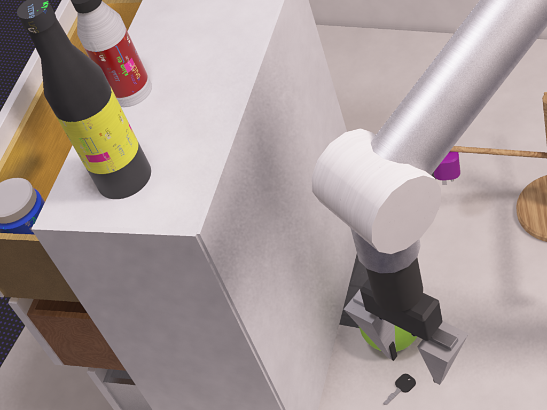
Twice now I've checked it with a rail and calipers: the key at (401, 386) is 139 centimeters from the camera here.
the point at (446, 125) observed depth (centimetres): 77.3
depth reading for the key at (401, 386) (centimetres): 139
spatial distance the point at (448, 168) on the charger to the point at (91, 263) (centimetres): 53.5
